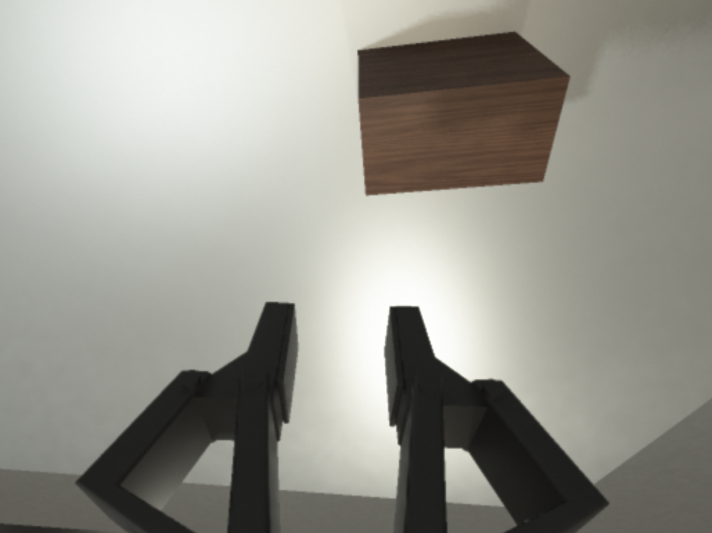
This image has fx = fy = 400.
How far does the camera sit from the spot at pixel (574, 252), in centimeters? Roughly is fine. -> about 37 cm
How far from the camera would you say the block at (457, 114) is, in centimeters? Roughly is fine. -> about 20 cm
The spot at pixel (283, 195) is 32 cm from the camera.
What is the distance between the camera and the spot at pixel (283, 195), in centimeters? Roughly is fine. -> 32 cm
